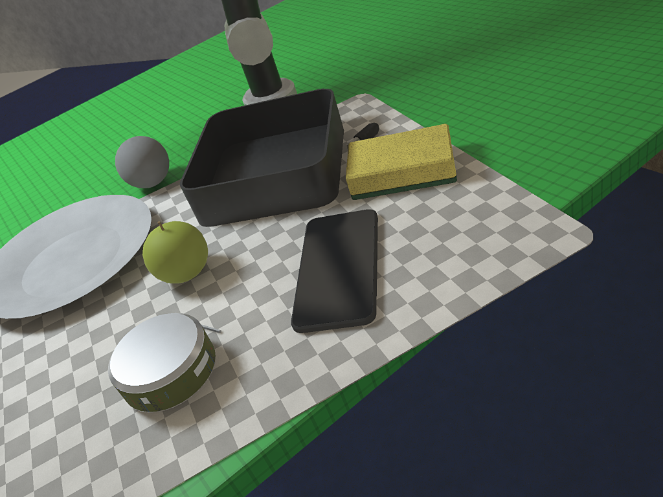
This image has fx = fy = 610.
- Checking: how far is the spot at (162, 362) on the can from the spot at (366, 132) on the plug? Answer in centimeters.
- around 37.8cm
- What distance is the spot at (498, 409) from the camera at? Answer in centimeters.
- around 148.8cm
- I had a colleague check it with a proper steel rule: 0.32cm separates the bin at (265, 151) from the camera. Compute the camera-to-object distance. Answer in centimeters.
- 0.32cm can't be right. It looks like about 78.4cm.
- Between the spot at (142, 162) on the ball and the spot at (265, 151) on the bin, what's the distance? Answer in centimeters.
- around 15.4cm
